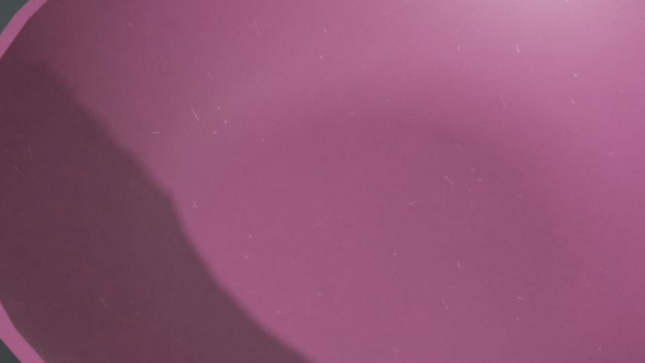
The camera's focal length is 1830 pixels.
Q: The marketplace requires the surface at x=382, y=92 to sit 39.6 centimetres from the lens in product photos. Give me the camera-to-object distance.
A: Around 38.5 centimetres.
